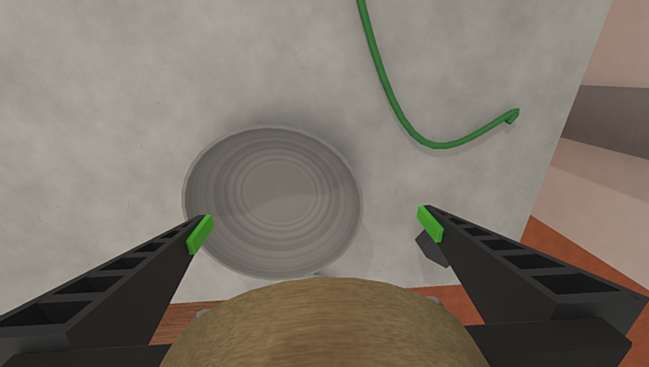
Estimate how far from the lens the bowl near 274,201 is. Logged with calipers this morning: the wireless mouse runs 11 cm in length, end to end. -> About 27.2 cm.
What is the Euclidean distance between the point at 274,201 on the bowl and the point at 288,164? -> About 4.7 cm.
